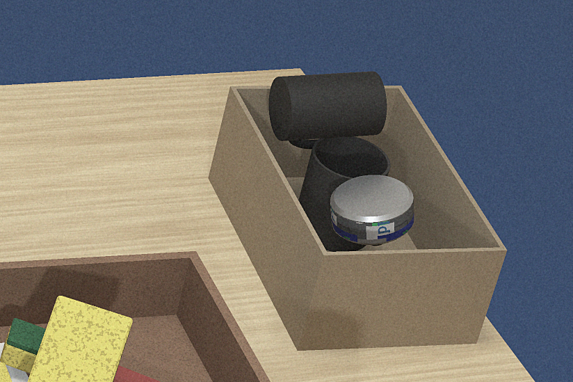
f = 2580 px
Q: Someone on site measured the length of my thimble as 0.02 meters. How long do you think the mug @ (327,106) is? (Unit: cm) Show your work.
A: Depth ≈ 269.7 cm
Edge pixels: (269, 114), (386, 107)
Apparent size = √((386 - 269)² + (114 - 107)²) = 117 px
Physical size = depth × apparent size / focal length = 269.7 × 117 / 2580 = 12.2 cm
